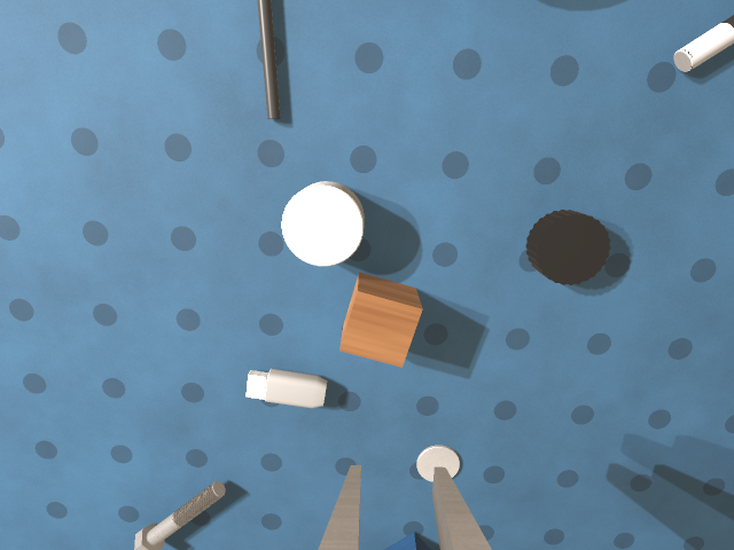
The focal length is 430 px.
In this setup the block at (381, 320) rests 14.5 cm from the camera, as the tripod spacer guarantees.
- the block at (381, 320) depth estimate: 14.5 cm.
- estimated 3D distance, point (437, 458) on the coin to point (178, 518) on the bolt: 11.4 cm.
